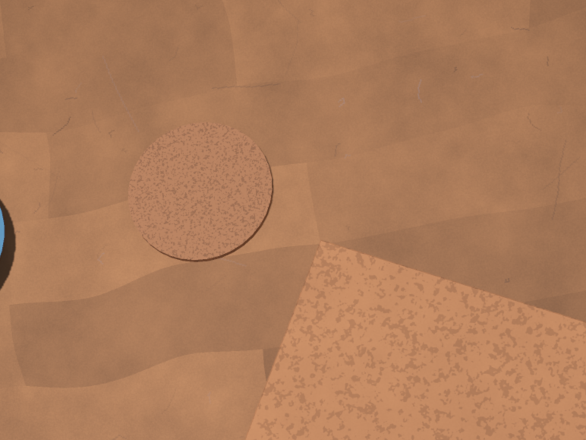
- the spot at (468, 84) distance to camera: 38 inches
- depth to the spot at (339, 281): 36 inches
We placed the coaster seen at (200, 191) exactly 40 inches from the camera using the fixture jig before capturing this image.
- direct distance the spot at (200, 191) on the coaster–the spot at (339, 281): 5 inches
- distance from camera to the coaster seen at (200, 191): 40 inches
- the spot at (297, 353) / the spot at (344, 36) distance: 9 inches
